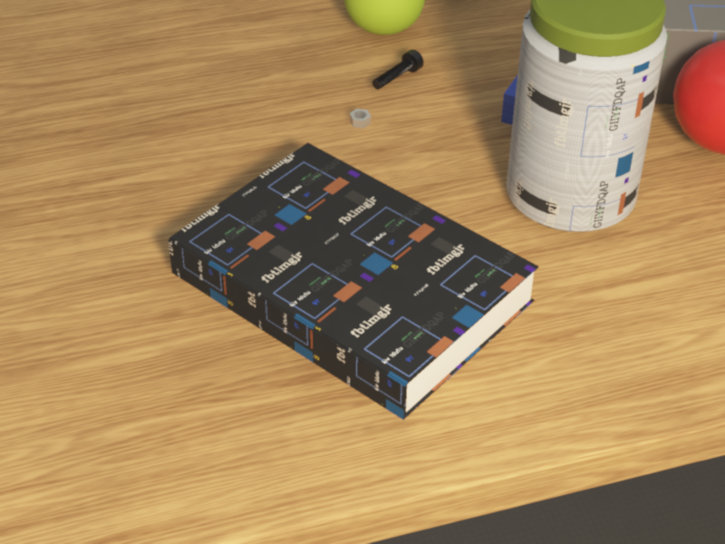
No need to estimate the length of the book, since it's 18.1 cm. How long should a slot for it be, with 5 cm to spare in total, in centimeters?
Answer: 23.1
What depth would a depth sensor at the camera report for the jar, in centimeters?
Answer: 79.1
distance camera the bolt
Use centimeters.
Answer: 97.7
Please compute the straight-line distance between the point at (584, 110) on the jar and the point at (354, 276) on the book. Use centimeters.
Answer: 16.3
